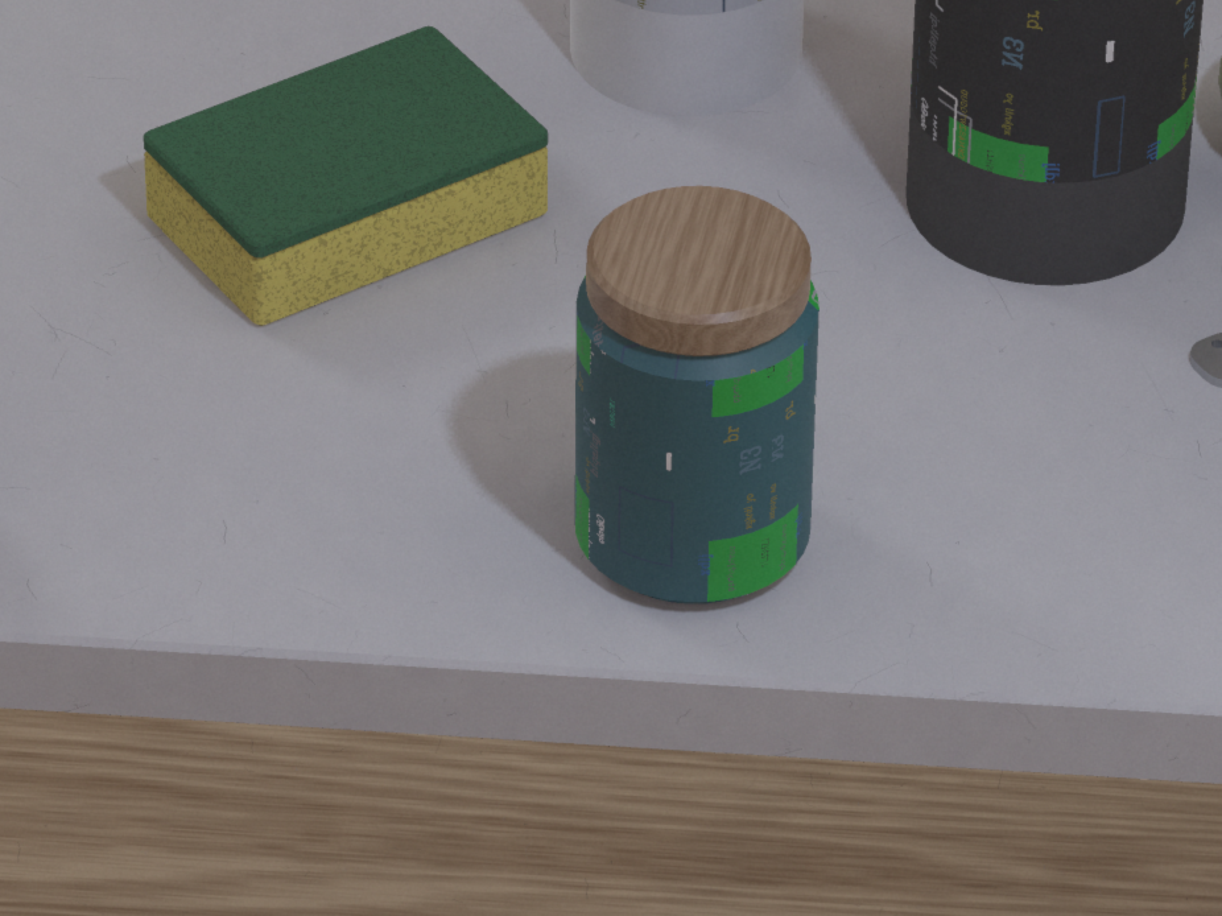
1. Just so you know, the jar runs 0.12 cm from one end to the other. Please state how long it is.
I think there's been a mix-up: it looks like 0.12 meters, not 0.12 cm.
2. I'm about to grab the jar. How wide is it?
I'd say 0.07 meters.
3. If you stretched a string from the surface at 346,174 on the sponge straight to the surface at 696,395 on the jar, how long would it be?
That's roughly 0.21 meters.
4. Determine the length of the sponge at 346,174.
Somewhere around 0.12 meters.
